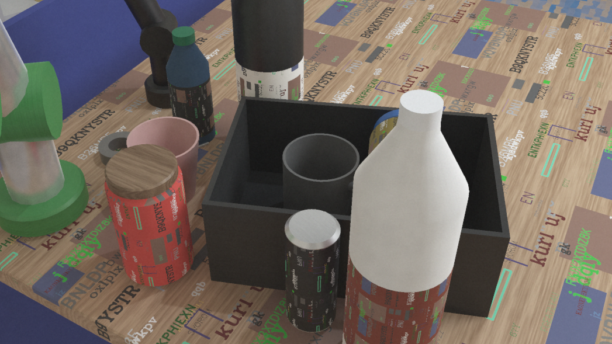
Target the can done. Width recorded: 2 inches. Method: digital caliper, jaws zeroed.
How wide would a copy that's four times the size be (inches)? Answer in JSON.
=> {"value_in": 8}
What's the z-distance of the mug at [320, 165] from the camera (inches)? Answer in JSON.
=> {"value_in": 32.1}
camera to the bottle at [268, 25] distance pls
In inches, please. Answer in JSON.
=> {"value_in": 29.9}
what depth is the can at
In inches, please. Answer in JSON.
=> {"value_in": 24.3}
